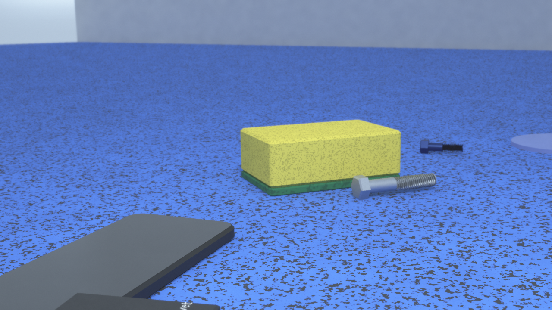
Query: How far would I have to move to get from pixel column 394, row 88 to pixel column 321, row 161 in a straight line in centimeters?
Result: 78.6 centimeters.
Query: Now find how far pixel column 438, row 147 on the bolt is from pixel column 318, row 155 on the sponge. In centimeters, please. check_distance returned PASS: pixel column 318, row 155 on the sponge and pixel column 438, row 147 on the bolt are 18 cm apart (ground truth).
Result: 18 centimeters.
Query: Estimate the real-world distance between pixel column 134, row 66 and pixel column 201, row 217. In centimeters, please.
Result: 167.8 centimeters.
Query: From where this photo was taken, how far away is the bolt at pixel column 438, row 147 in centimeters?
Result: 62.4 centimeters.
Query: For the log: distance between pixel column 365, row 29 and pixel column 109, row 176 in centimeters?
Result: 274.7 centimeters.
